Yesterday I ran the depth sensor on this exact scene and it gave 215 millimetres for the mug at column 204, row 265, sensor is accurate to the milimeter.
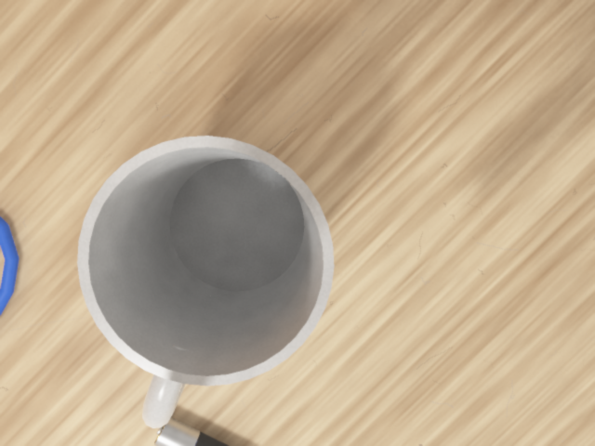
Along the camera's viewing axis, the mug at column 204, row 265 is 215 millimetres out.
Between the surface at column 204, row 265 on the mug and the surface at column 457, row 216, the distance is 131 millimetres.
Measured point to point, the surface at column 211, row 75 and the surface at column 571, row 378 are 246 millimetres apart.
